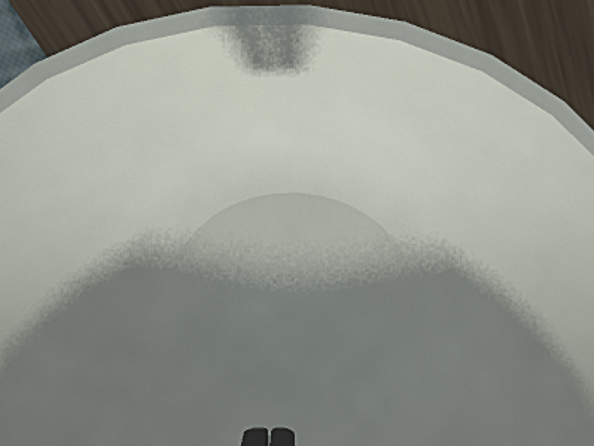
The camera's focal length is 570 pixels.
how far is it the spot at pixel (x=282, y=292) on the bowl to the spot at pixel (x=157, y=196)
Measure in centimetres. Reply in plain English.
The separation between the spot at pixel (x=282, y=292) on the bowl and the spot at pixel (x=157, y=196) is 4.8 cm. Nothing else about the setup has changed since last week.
It comes to 4.8 cm.
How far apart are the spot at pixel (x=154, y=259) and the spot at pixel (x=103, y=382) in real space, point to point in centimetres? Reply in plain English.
Straight line: 4.5 cm.
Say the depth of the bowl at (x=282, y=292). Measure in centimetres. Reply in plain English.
18 cm.
